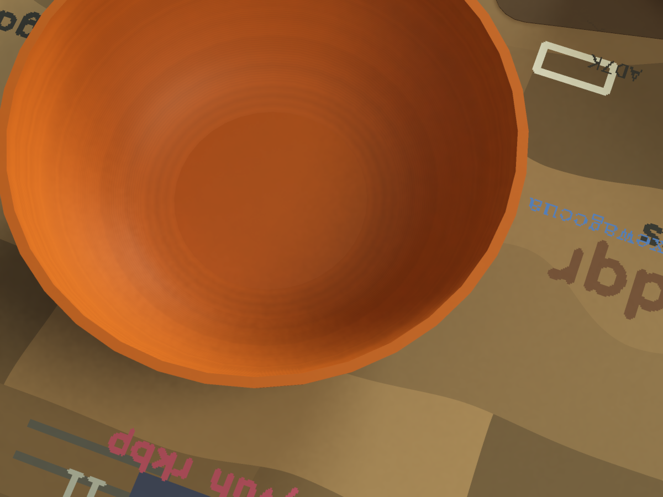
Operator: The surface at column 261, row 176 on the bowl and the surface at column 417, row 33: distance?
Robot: Looks like 2.6 in.
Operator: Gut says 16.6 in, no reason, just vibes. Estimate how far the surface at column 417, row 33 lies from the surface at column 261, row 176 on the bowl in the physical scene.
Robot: Around 2.6 in, point to point.
